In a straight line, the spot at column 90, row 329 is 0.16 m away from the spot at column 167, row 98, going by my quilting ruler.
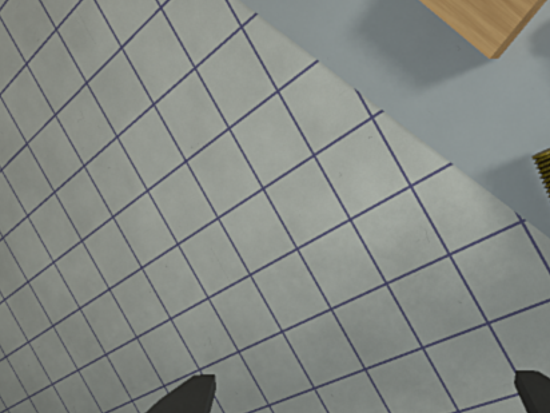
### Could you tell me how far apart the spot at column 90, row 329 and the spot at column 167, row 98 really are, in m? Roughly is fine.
0.16 m

